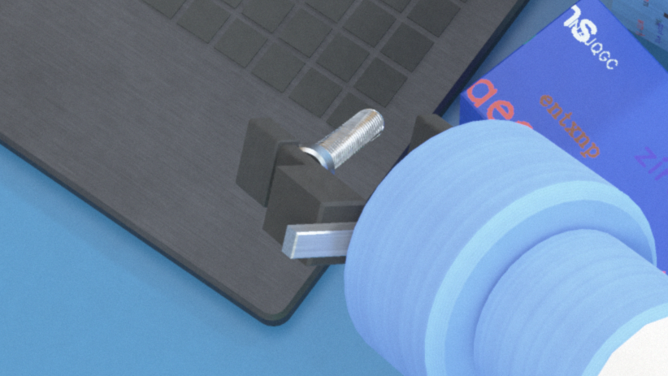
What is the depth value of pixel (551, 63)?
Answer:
111 cm
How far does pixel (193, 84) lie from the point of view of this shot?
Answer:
119 cm
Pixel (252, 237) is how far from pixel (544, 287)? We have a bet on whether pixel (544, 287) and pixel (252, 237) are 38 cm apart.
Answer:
39 cm
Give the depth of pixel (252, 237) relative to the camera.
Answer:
117 cm
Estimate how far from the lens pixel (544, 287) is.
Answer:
79 cm
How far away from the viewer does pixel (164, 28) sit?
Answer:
120 cm
